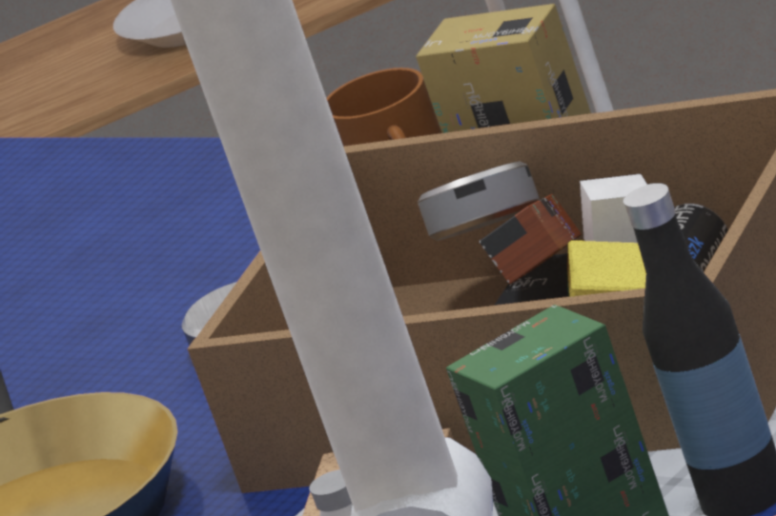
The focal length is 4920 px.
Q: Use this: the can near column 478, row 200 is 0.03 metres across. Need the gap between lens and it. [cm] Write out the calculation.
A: True size ≈ 3.0 cm (your figure)
Opposite edges: (470, 176), (486, 224)
Apparent size = √((486 − 470)² + (224 − 176)²) = 51 px
Depth = focal length × true size / apparent size = 4920 × 3.0 / 51 = 289.4 cm
